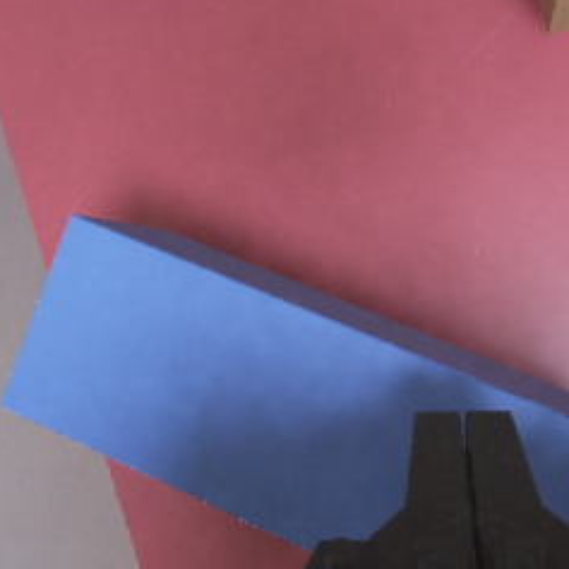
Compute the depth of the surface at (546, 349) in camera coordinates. 181 mm
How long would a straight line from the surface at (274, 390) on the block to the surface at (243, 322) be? 18 mm
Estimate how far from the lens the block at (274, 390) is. 156 mm
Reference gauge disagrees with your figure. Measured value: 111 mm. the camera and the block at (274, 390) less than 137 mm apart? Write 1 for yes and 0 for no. 1
